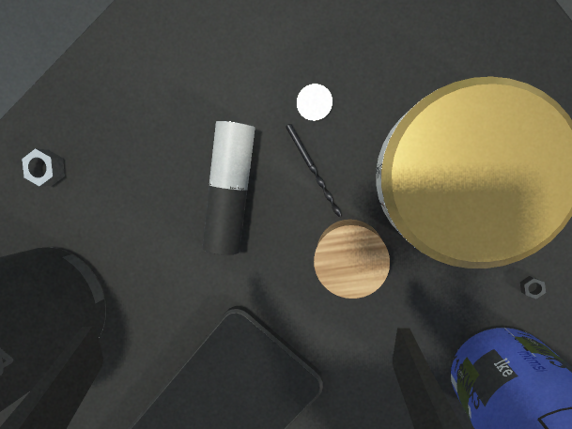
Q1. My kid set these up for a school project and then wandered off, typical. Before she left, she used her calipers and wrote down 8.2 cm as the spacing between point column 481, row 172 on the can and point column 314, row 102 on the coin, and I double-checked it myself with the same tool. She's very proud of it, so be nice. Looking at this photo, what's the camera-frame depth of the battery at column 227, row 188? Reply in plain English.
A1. The camera sees the battery at column 227, row 188 at a depth of 17.7 cm.

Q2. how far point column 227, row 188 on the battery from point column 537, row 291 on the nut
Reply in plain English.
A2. The 3D distance between point column 227, row 188 on the battery and point column 537, row 291 on the nut comes to 15.5 cm.

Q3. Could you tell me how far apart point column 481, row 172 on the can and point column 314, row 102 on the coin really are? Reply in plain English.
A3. A string stretched from point column 481, row 172 on the can to point column 314, row 102 on the coin would measure 8.2 cm.

